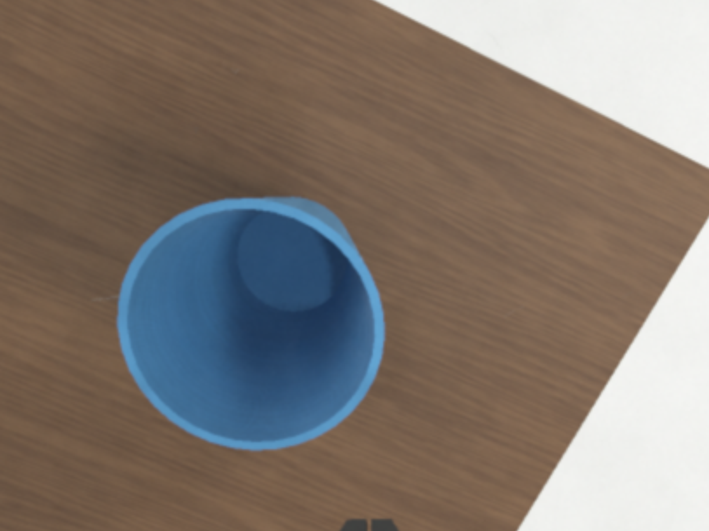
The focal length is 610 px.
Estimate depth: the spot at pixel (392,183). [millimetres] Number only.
292

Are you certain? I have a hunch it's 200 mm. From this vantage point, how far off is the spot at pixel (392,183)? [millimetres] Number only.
292

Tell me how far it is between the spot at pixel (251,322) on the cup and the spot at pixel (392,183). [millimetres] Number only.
94

